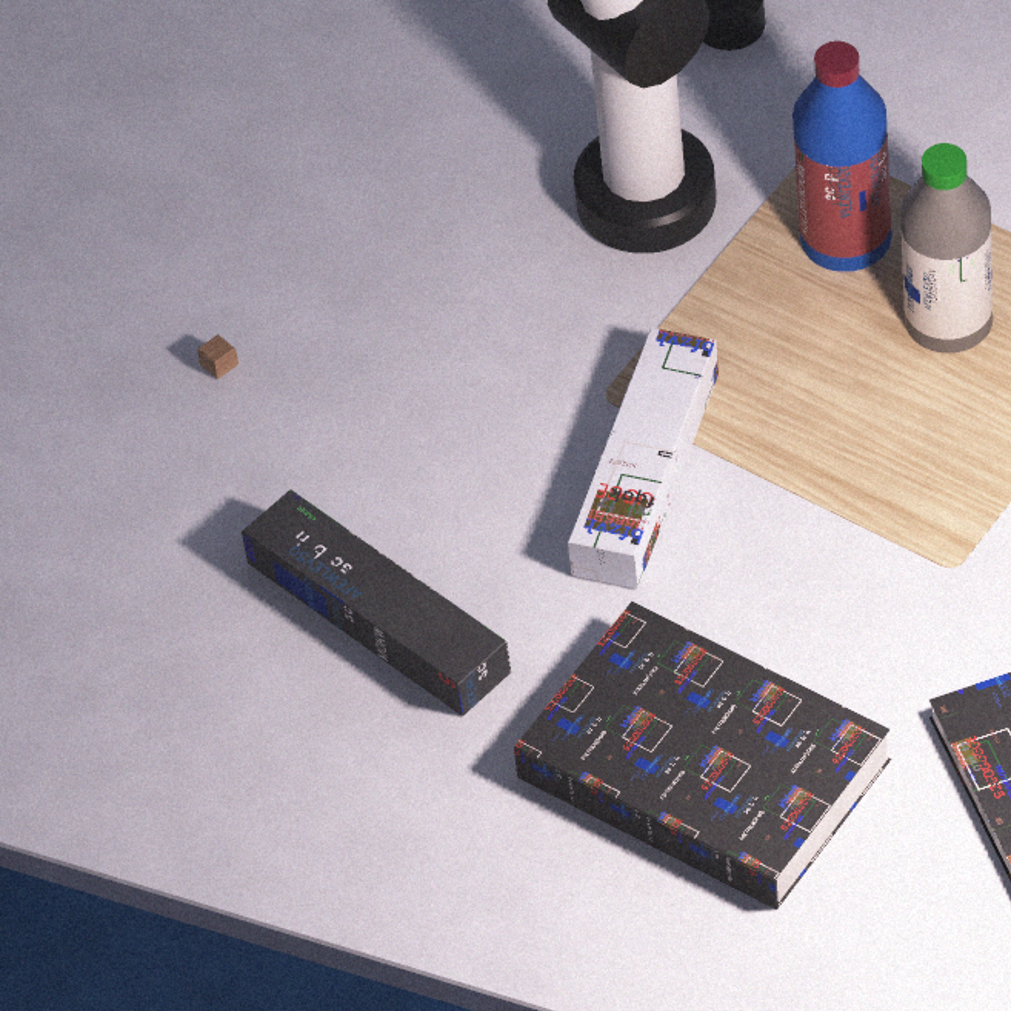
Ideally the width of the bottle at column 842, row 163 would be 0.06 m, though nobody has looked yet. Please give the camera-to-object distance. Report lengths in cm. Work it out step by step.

True size ≈ 6.1 cm
Edge pixels: (796, 159), (887, 154)
Size in pixels = sqrt((887 - 796)^2 + (159 - 154)^2) = 91 px
Focal length ≈ 5790 px
Depth = focal length * true size / size in pixels = 5790 * 6.1 / 91 = 388.1 cm
